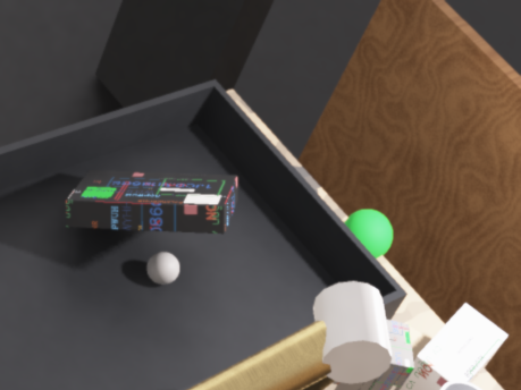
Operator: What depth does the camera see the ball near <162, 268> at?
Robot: around 1.98m
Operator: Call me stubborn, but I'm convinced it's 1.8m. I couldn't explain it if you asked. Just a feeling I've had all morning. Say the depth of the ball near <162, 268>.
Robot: around 1.98m
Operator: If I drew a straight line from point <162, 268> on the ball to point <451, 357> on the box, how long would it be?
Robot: around 0.36m
